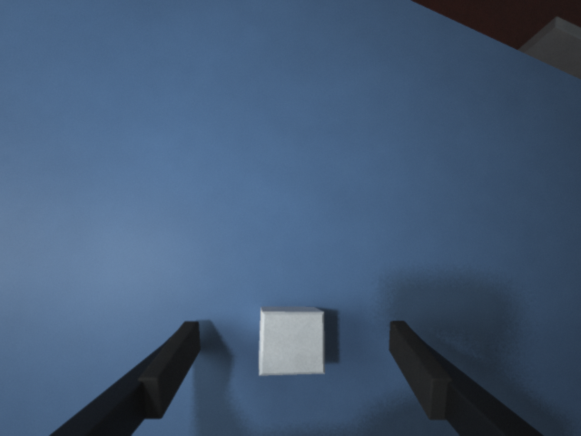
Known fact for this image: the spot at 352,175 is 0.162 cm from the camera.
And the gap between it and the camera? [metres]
It looks closer to 0.162 meters, so I'd double-check that 0.162 cm.
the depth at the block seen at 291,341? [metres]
~0.111 meters
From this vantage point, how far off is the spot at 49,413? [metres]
~0.111 meters
